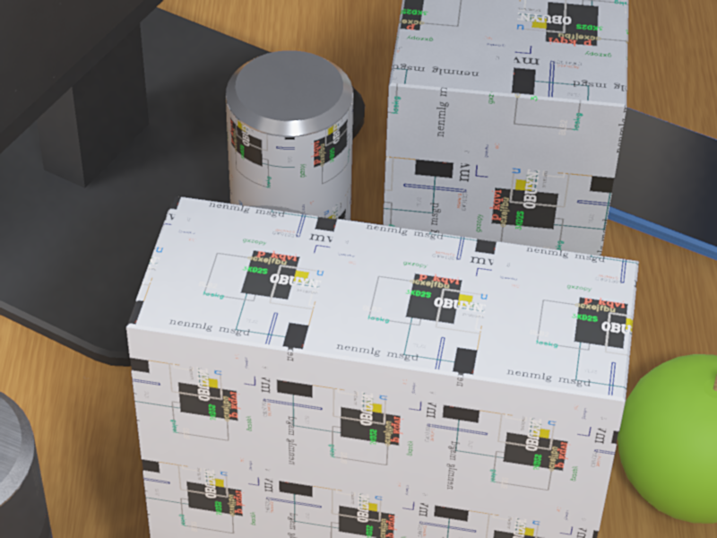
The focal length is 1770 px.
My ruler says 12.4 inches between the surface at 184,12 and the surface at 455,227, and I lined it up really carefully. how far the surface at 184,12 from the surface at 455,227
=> 12.4 inches
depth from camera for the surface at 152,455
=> 23.5 inches
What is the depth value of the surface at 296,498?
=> 23.7 inches
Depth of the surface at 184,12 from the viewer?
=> 38.7 inches
